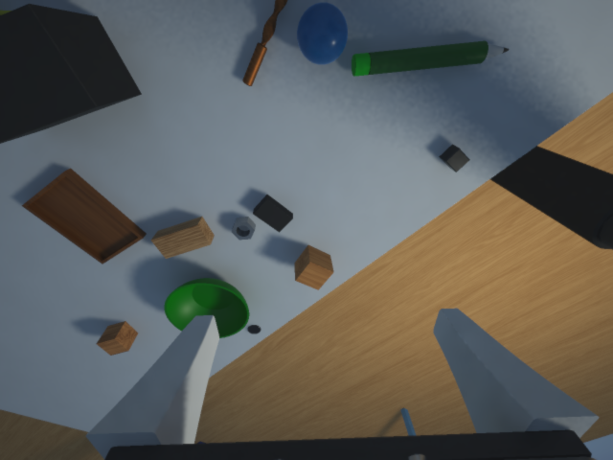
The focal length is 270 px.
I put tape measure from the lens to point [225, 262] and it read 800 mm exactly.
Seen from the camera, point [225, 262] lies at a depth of 800 mm.
